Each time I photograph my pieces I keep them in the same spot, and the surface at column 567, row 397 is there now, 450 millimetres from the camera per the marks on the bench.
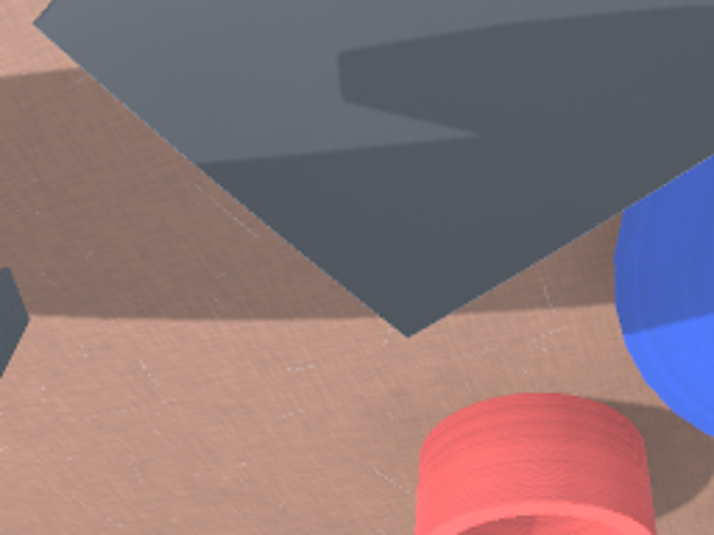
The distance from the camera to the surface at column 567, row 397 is 450 millimetres.
